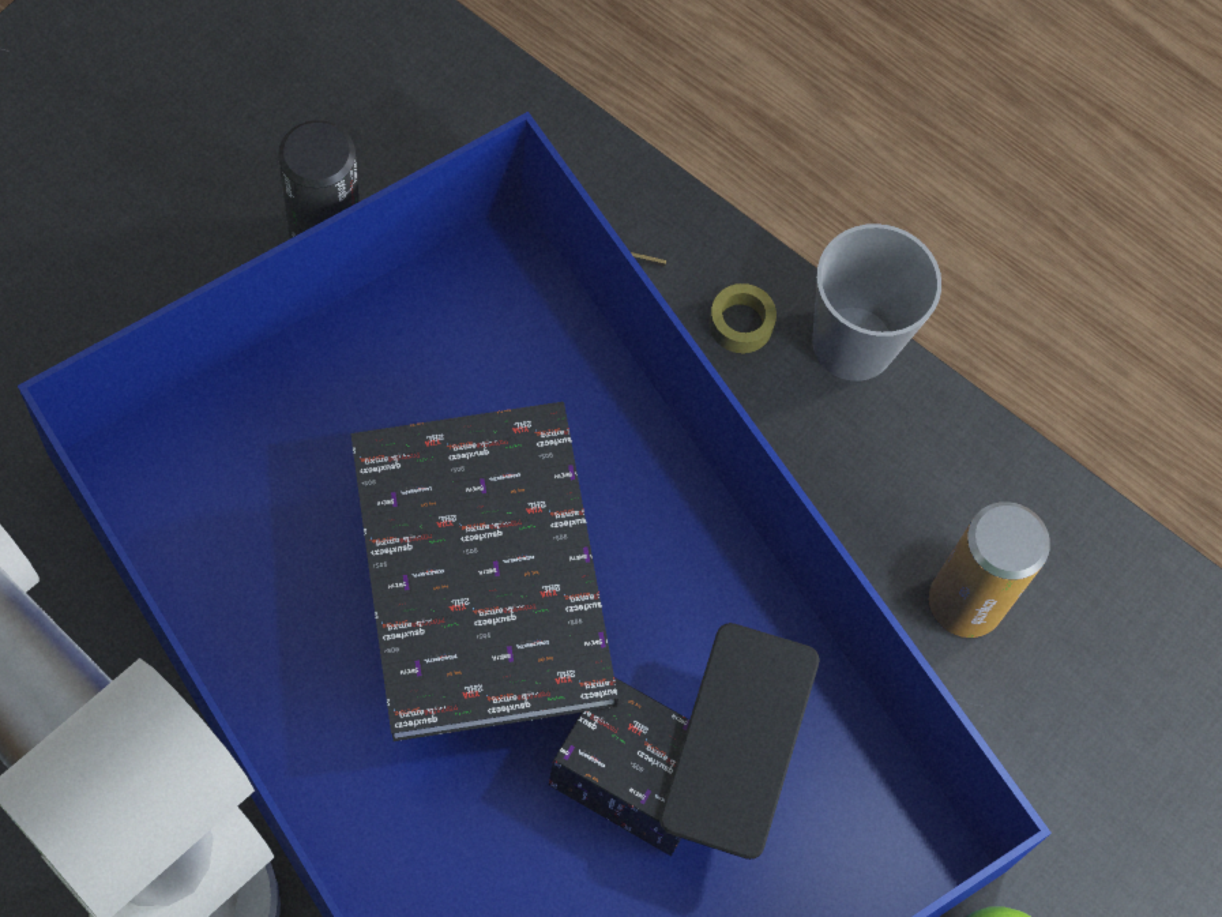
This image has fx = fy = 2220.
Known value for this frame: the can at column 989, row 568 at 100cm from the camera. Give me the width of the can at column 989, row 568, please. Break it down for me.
Depth ~ 100.0 cm (given)
Opposite edges: (955, 548), (1020, 591)
Span in pixels = sqrt((1020 - 955)**2 + (591 - 548)**2) = 78 px
True span = depth * span in pixels / focal length = 100.0 * 78 / 2220 = 3.5 cm
